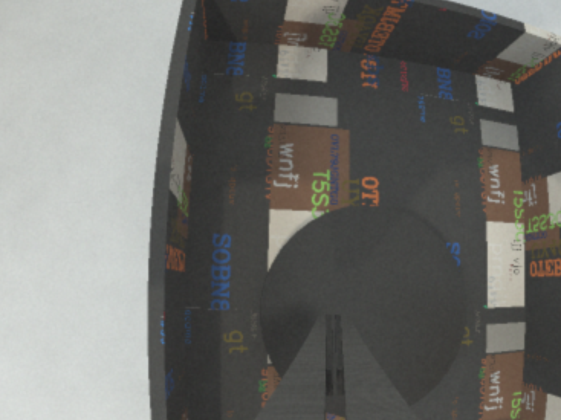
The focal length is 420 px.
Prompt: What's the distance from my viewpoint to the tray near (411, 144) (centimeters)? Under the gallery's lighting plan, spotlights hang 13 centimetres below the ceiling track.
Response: 18.1 centimetres

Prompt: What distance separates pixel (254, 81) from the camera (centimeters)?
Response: 18 centimetres

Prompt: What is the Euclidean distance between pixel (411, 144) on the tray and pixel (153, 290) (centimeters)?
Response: 12.7 centimetres

